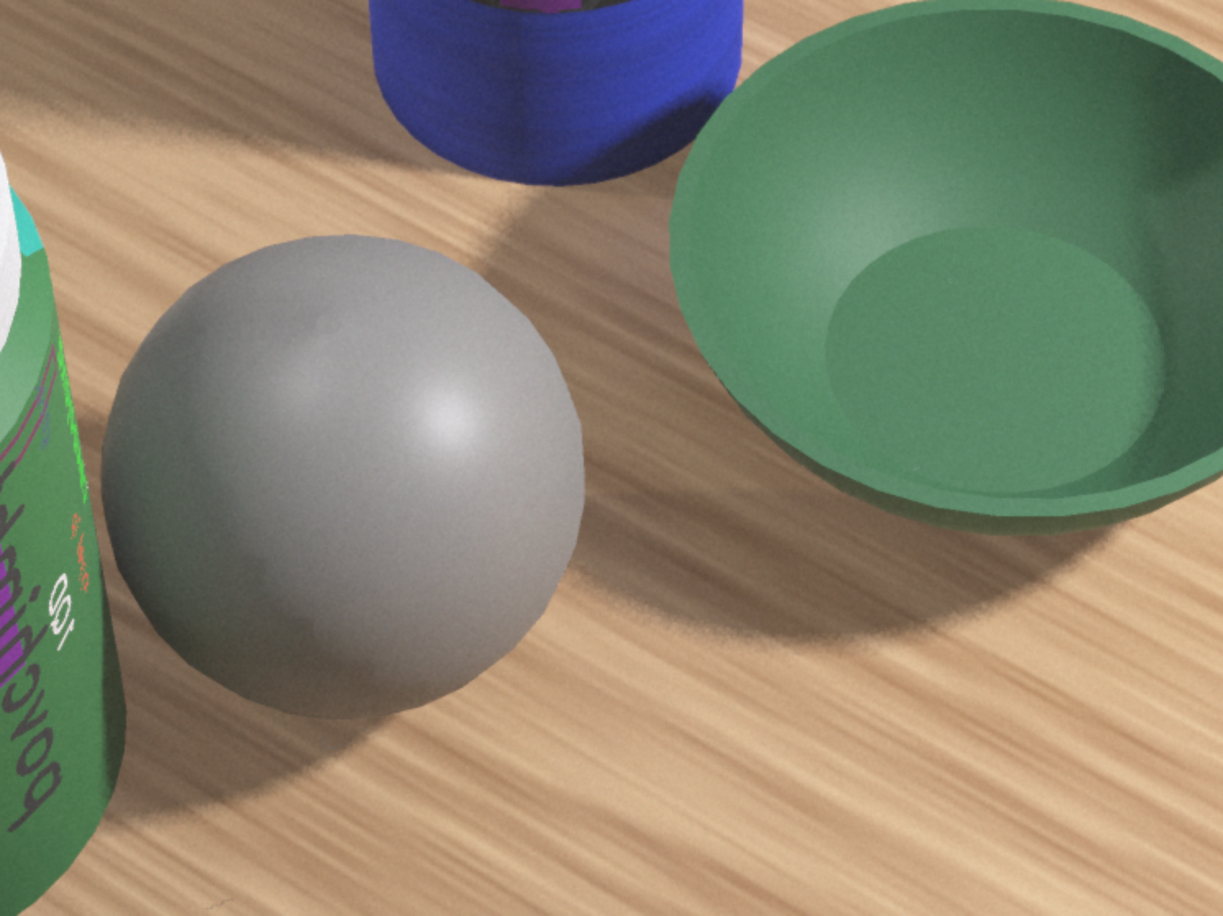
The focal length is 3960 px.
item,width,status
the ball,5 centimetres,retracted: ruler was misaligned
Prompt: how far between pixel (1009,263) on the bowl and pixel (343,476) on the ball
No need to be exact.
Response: 14 centimetres

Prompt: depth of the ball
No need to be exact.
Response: 51 centimetres

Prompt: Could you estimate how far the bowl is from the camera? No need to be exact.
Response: 60 centimetres

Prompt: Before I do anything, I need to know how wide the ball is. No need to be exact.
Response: 6 centimetres

